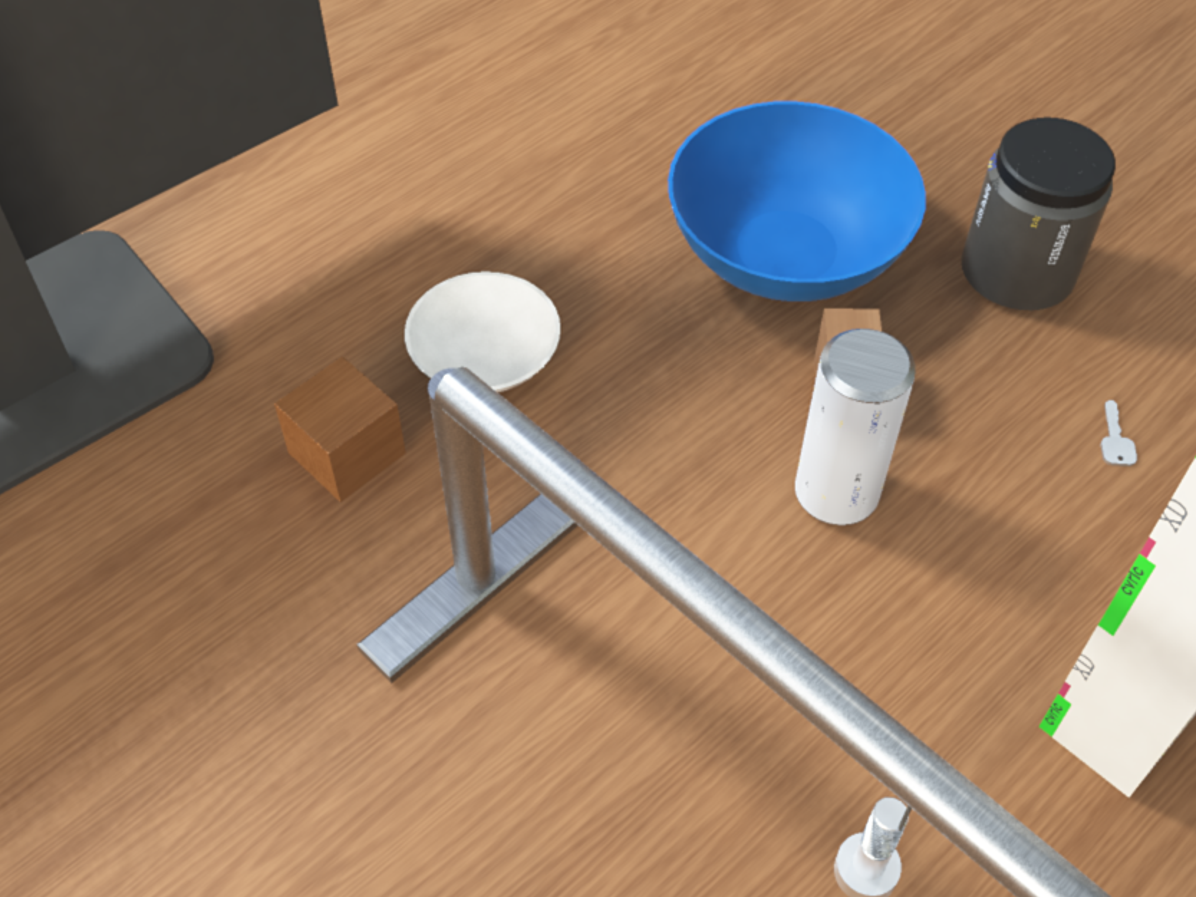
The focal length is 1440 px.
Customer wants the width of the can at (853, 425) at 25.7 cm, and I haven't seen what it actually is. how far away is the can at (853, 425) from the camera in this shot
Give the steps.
True size ≈ 5.1 cm
Endpoints: (808, 418), (897, 435)
Size in the image = √((897 − 808)² + (435 − 418)²) = 91 px
Depth = focal length × true size ÷ size in the image = 1440 × 5.1 ÷ 91 = 80.7 cm
